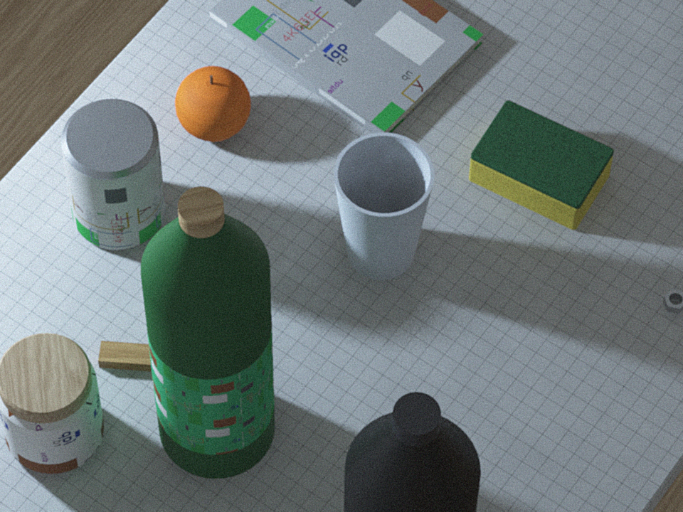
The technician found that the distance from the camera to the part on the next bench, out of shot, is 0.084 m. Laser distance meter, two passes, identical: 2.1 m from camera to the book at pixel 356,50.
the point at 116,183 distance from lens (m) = 1.9
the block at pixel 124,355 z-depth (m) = 1.9
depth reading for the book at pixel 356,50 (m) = 2.1
